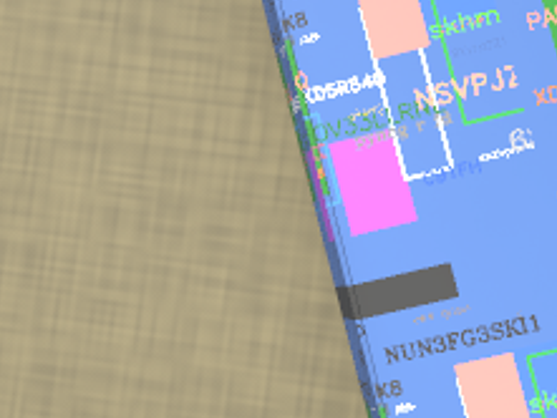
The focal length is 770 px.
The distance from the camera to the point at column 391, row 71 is 15.2cm.
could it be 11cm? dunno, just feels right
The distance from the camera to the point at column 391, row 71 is 15.2cm.
